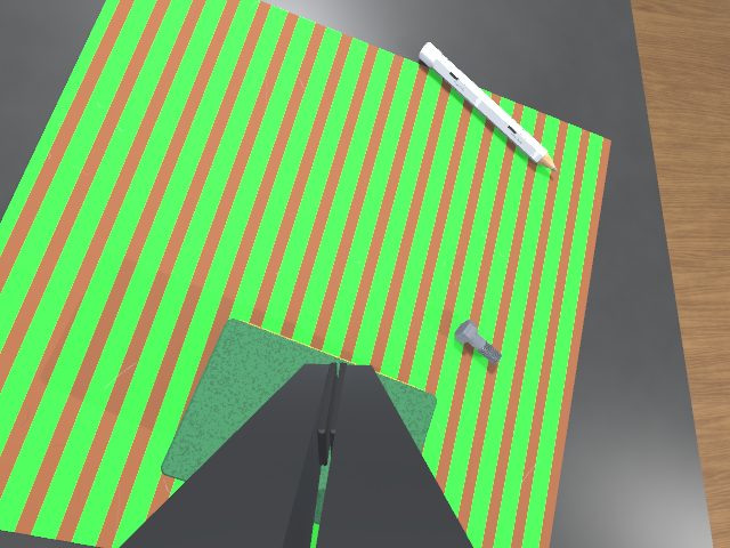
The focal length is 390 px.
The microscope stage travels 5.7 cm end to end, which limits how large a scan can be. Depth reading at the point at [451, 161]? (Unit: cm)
The point at [451, 161] sits about 24.5 cm away.

